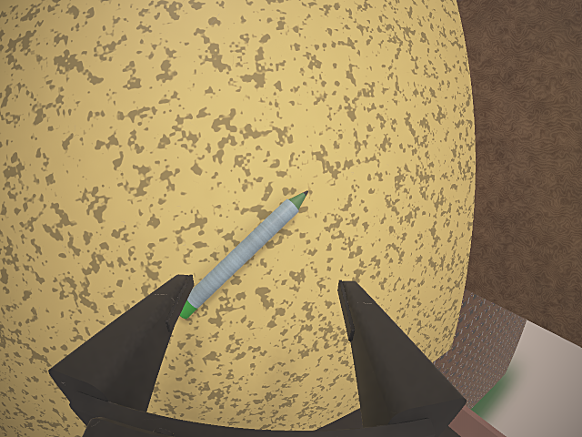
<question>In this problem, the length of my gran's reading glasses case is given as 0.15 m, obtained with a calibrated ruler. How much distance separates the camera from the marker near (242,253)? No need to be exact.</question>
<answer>Around 0.2 m.</answer>
